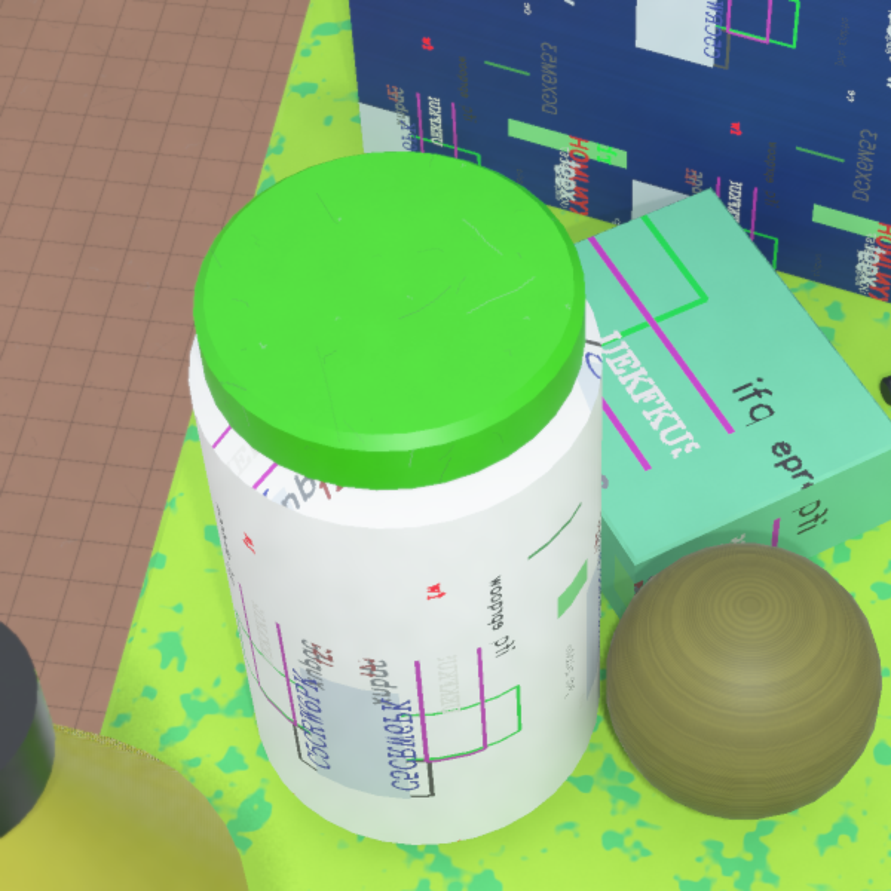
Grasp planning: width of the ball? About 5.5 centimetres.
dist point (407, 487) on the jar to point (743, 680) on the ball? About 9.7 centimetres.
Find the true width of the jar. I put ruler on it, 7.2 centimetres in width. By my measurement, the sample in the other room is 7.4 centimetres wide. 7.2 centimetres.
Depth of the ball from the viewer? About 49.8 centimetres.
